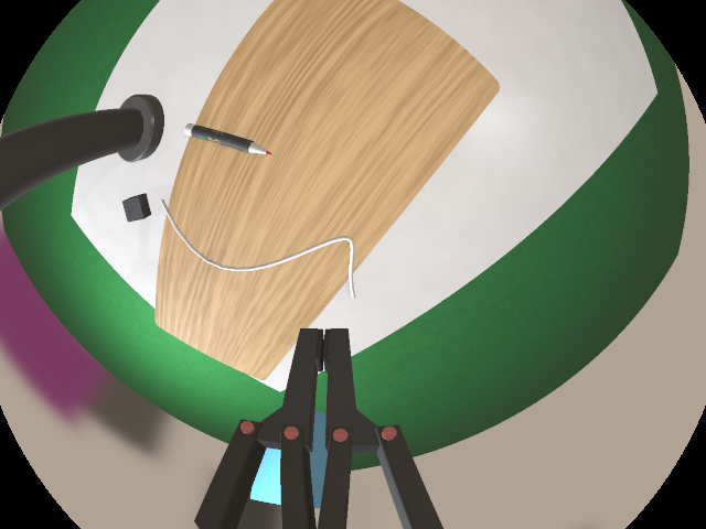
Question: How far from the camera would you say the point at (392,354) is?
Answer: 1536 millimetres

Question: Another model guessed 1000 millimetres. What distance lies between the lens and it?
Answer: 1536 millimetres

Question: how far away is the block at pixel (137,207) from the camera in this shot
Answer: 222 millimetres

